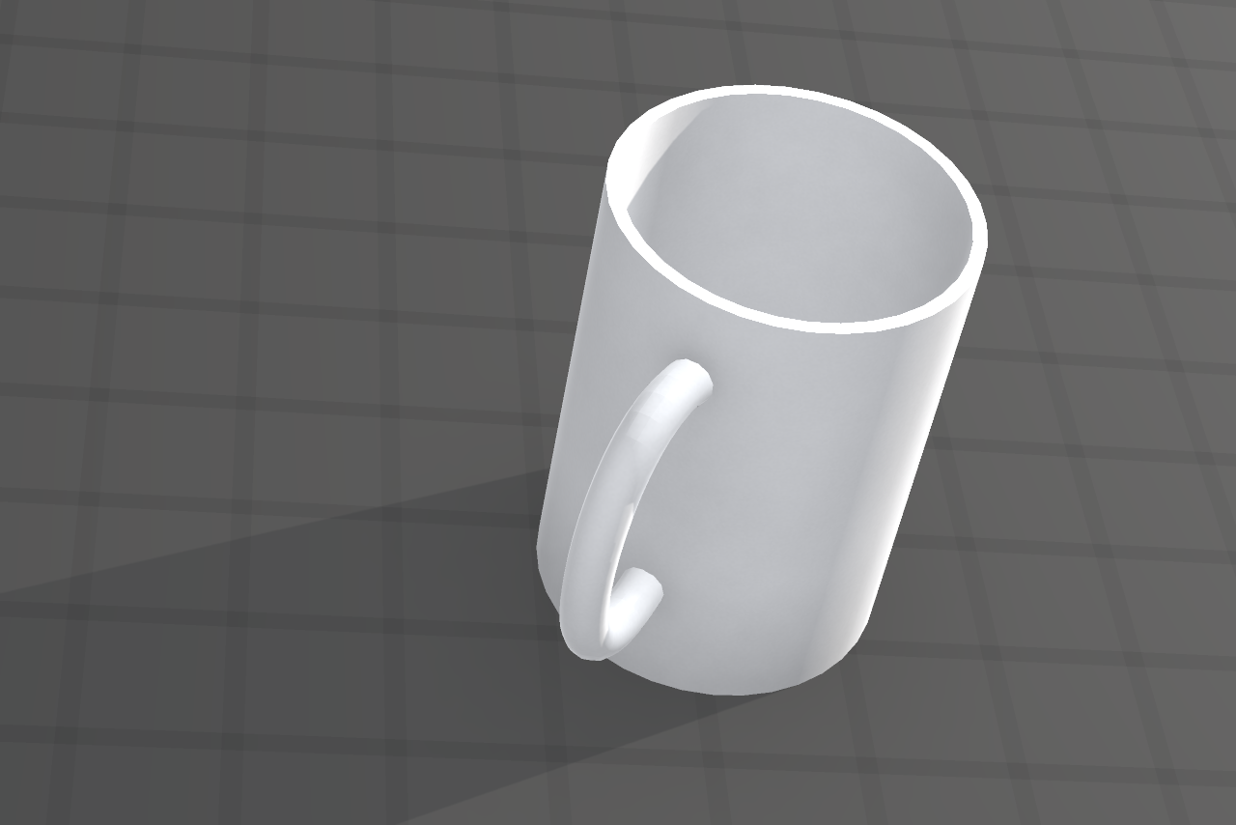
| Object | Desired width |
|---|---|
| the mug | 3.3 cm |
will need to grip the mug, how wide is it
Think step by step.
Distance from the camera ≈ 54.6 cm
Edge pixels: (572, 357), (930, 425)
Size in pixels = √((930 - 572)² + (425 - 357)²) = 364 px
Focal length ≈ 2640 px
Real size = distance from the camera × size in pixels / focal length = 54.6 × 364 / 2640 = 7.5 cm
